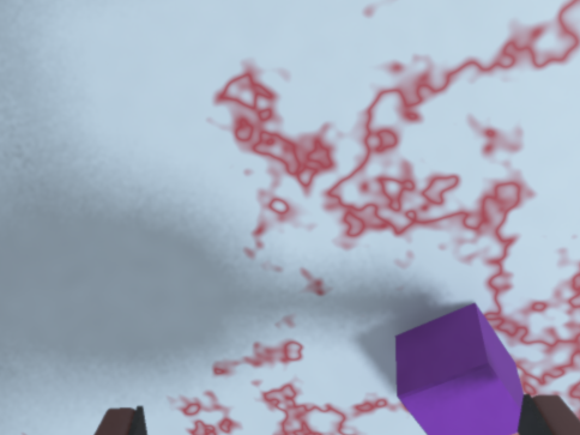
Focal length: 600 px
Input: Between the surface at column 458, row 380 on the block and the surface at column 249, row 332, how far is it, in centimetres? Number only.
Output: 7.1
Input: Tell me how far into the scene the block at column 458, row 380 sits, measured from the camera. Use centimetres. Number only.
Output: 16.3
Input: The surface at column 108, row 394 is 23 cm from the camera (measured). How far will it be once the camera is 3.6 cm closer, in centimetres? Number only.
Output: 19.4
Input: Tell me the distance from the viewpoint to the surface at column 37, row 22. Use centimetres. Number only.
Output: 16.1
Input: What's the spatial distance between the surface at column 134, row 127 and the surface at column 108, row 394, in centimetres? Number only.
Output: 11.3
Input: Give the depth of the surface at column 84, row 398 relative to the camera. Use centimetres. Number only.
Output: 23.3
